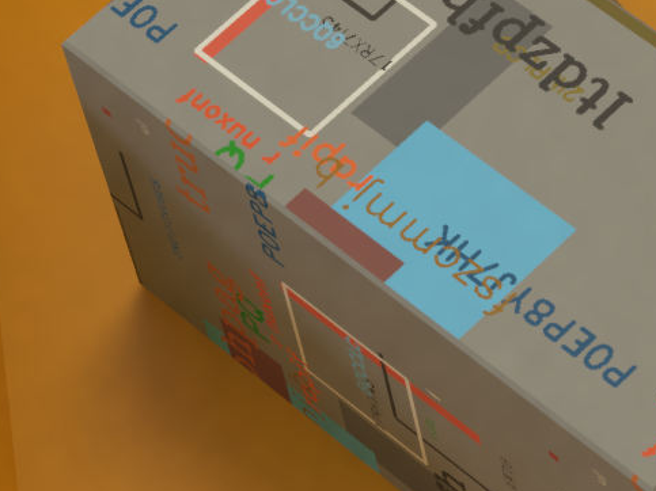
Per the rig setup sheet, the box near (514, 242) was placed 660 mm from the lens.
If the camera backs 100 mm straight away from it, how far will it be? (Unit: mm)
760

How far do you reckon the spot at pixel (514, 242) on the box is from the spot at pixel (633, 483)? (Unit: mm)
52

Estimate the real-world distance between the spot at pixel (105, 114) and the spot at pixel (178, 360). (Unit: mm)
66

